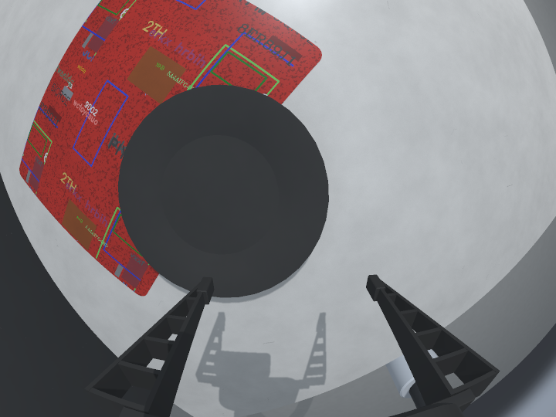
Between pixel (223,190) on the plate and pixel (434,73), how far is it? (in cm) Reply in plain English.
That's roughly 24.5 centimeters.
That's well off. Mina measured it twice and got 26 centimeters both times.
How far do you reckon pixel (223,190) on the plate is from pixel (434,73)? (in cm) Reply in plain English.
I'll go with the given 26 centimeters.
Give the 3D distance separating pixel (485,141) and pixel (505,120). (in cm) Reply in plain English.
It comes to 6.1 centimeters.
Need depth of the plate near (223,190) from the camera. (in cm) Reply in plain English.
Depth: 22.2 centimeters.
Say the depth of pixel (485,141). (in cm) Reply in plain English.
Depth: 21.9 centimeters.
